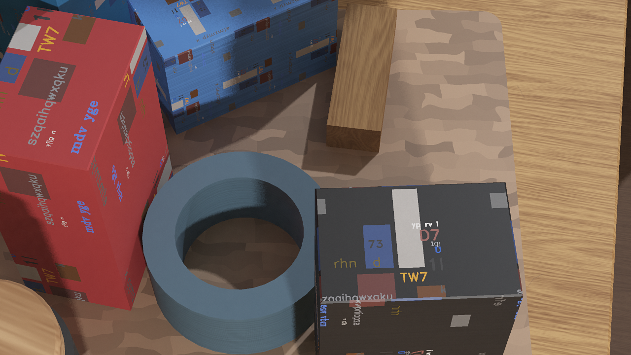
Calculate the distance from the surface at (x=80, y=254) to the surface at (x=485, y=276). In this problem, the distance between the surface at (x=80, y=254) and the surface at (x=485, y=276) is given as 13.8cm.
13.8cm.

